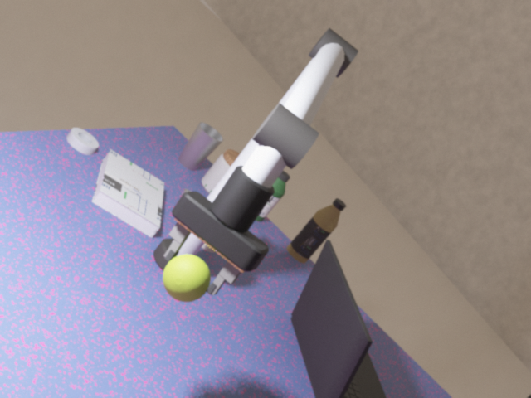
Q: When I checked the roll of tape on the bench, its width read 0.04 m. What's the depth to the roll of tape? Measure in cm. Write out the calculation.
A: Real span = 4.0 cm (given)
Endpoints: (69, 132), (95, 149)
Span in pixels = sqrt((95 - 69)^2 + (149 - 132)^2) = 31 px
Focal length: about 940 px
Depth = focal length * real span / span in pixels = 940 * 4.0 / 31 = 121.3 cm
